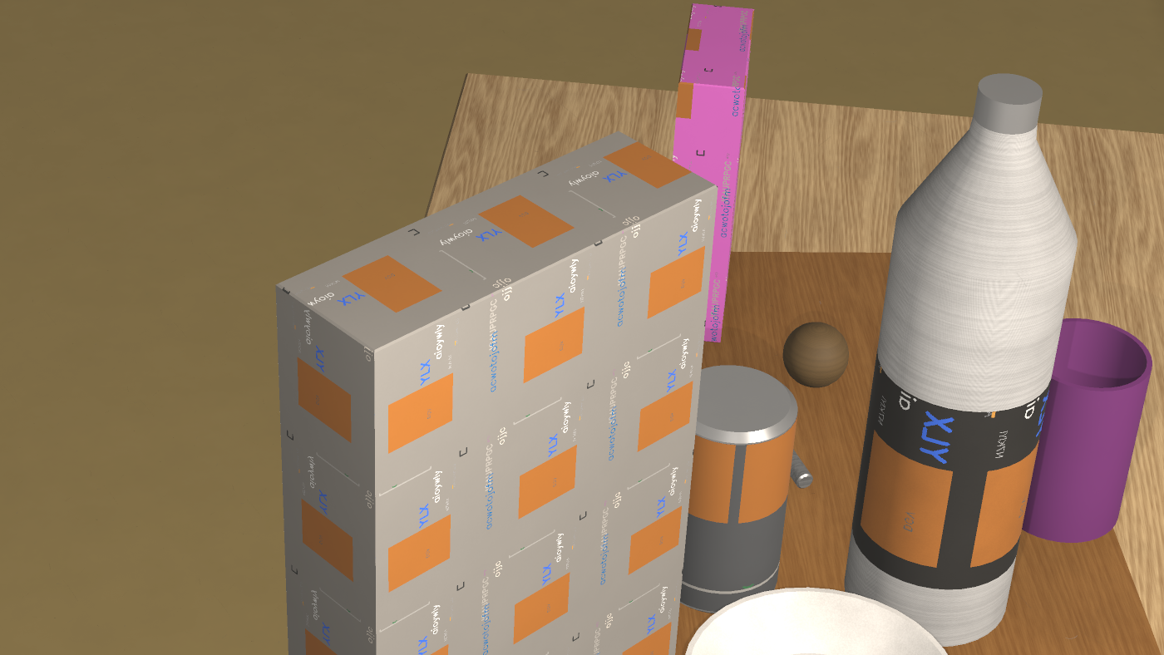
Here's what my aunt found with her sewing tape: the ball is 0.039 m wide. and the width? 0.039 m
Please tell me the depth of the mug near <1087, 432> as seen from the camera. 1.286 m
